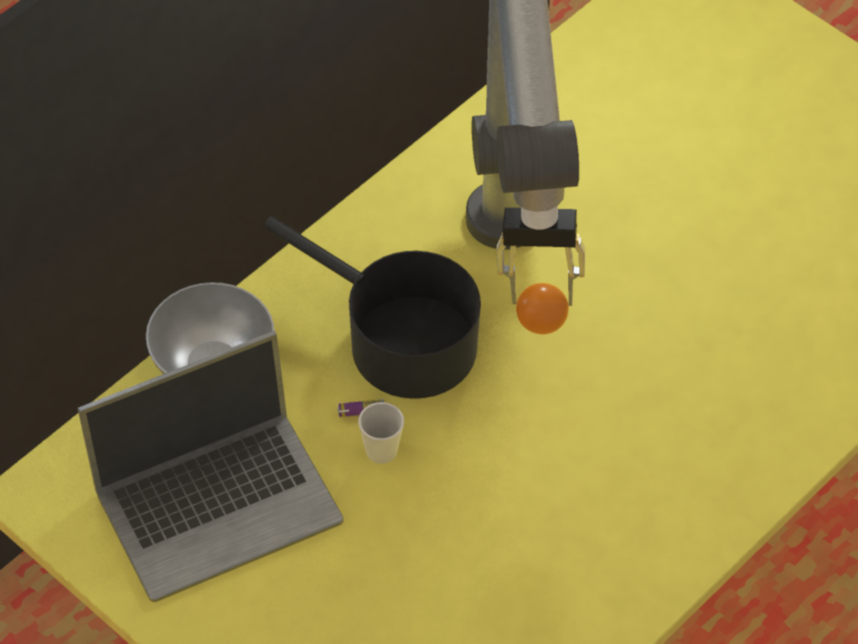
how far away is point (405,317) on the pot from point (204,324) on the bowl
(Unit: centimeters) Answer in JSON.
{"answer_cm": 31}
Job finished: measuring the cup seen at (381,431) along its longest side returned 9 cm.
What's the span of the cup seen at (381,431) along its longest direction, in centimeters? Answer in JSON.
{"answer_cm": 9}
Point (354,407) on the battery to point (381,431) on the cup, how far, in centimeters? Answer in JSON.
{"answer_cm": 6}
